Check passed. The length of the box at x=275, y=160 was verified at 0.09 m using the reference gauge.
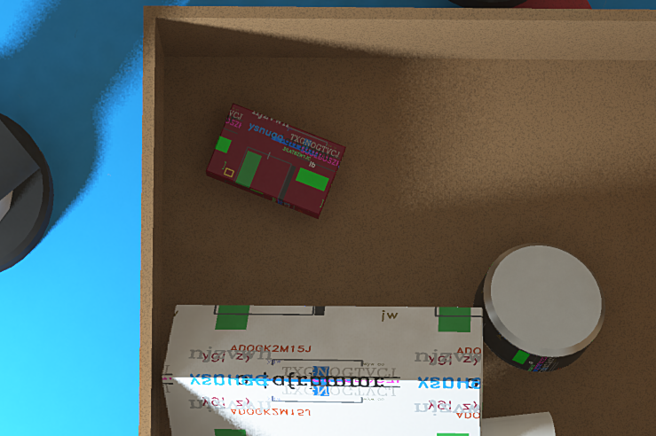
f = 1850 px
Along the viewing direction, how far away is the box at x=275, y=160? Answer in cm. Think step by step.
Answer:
Actual size = 9.0 cm (your figure)
Edge pixels: (218, 138), (332, 183)
Apparent size = sqrt((332 - 218)^2 + (183 - 138)^2) = 123 px
Depth = focal length * actual size / apparent size = 1850 * 9.0 / 123 = 135.4 cm
